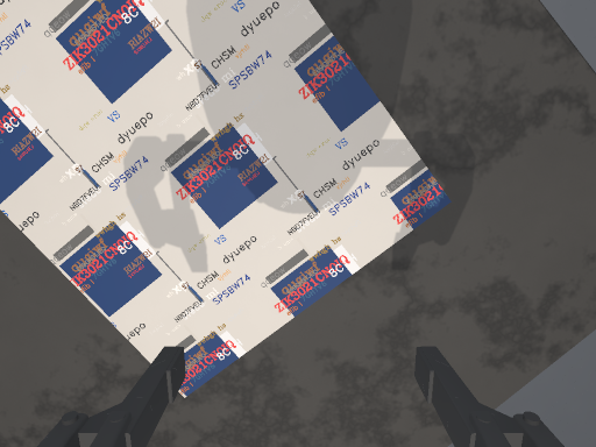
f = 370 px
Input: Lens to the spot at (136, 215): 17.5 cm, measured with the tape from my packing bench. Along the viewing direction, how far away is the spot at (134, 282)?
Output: 18.2 cm from the camera.
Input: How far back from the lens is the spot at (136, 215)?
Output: 17.5 cm from the camera.
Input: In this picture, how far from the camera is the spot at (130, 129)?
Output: It's 16.7 cm away.
